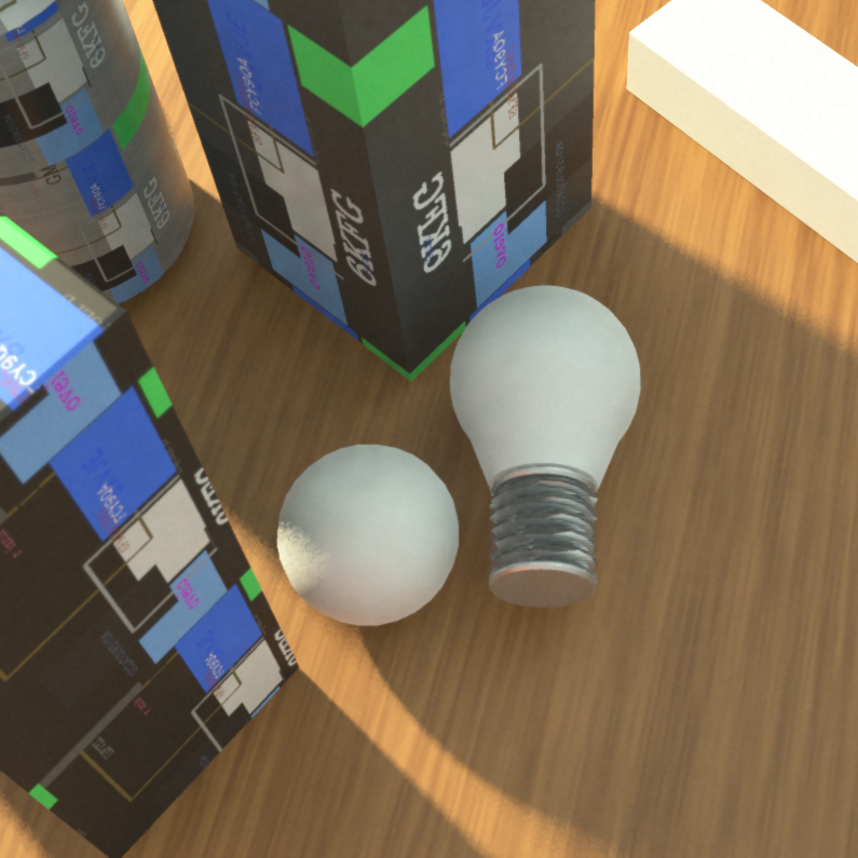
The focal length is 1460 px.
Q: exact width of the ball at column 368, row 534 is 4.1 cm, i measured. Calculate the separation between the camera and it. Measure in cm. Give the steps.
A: Physical size ≈ 4.1 cm (your figure)
Opposite edges: (277, 535), (458, 535)
Apparent size = 458 - 277 = 181 px
Depth = focal length · physical size / apparent size = 1460 · 4.1 / 181 = 33.1 cm
